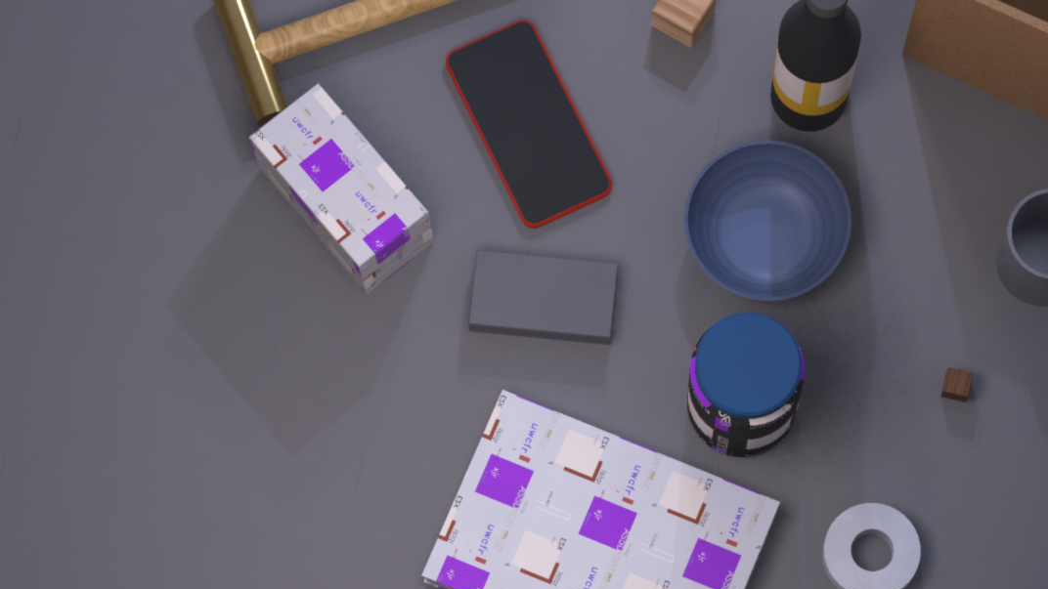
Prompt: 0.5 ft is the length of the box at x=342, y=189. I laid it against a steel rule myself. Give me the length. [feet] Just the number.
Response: 0.5

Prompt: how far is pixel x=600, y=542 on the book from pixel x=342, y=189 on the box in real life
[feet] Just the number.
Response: 1.1

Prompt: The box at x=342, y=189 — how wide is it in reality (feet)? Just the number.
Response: 0.3

